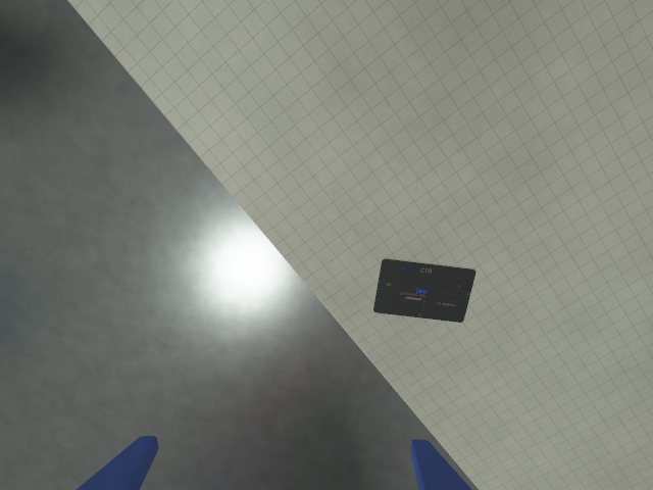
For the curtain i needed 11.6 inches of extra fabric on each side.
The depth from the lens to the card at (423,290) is 14.8 inches.
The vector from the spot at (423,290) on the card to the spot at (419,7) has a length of 9.1 inches.
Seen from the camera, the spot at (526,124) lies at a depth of 13 inches.
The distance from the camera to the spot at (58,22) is 43.7 inches.
